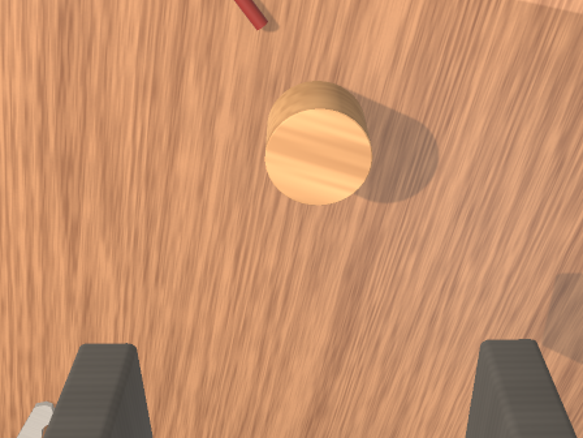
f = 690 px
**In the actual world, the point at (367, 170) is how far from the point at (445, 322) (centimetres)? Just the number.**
8.2

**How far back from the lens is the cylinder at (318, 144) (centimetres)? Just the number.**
18.4

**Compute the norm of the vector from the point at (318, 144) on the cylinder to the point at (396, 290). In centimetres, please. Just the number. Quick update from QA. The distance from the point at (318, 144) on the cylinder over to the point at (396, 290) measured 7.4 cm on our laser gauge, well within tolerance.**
7.4

